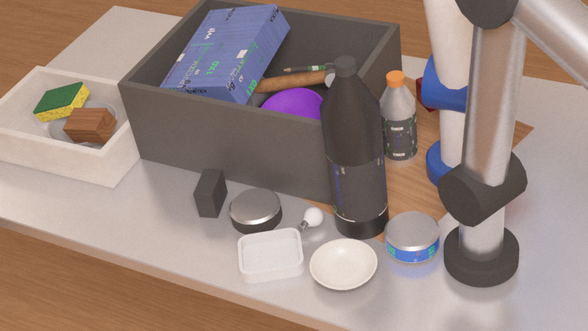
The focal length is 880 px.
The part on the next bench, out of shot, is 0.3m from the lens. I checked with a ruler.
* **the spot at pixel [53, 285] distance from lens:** 2.5m.
